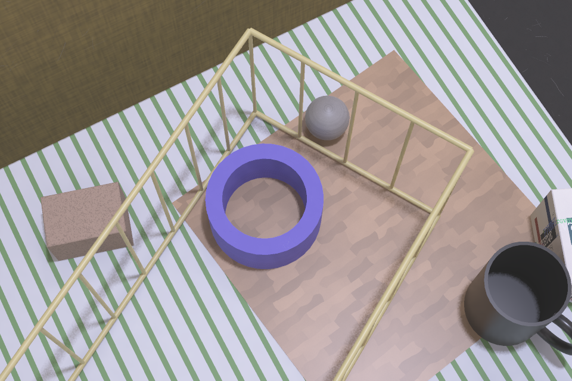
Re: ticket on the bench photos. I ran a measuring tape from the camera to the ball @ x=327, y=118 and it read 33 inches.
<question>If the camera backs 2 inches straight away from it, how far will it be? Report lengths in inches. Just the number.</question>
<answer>35</answer>
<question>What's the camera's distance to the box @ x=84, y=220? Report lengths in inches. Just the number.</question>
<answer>31.4</answer>
